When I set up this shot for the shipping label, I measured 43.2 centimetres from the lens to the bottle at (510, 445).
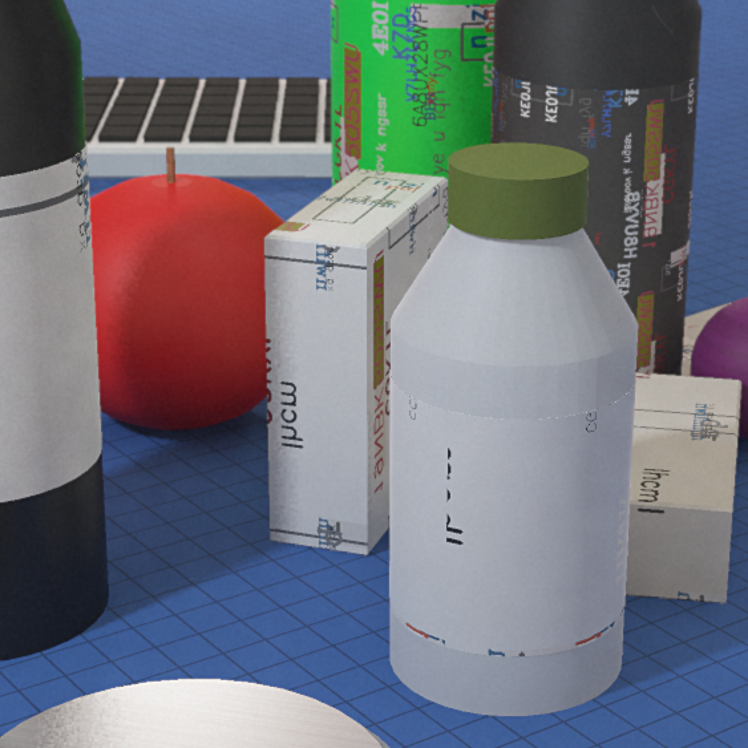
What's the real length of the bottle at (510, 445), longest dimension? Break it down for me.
Distance ≈ 43.2 cm (from the question)
Opposite edges: (510, 715), (515, 143)
Span in the image = √((515 − 510)² + (715 − 143)²) = 572 px
Focal length ≈ 2000 px
Physical span = distance × span in the image ÷ focal length = 43.2 × 572 ÷ 2000 = 12.4 cm
